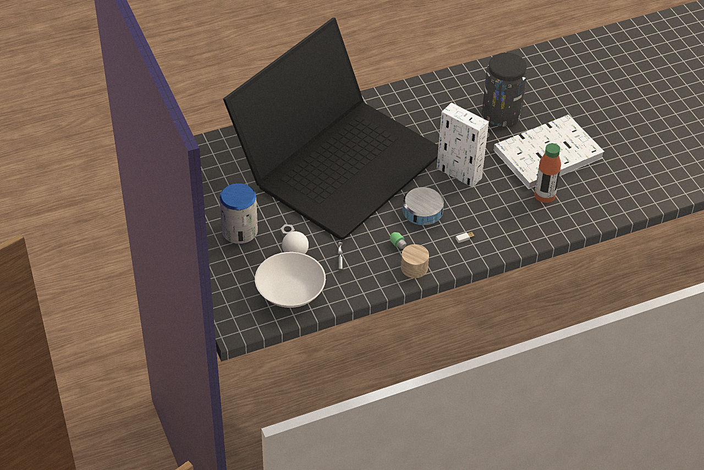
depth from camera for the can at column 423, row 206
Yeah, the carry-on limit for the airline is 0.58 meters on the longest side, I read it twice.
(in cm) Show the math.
Actual size ≈ 8.2 cm
Opposite edges: (403, 204), (442, 208)
Apparent size = √((442 - 403)² + (208 - 204)²) = 39 px
Focal length ≈ 1440 px
Distance from the camera = focal length · actual size / apparent size = 1440 · 8.2 / 39 = 302.8 cm
